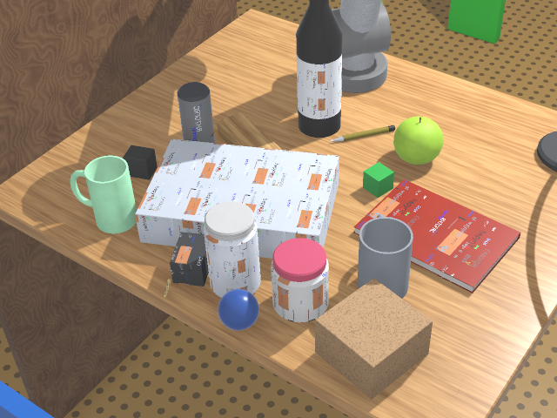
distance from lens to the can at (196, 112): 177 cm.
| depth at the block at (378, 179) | 174 cm |
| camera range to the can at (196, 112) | 177 cm |
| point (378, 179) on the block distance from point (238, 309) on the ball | 44 cm |
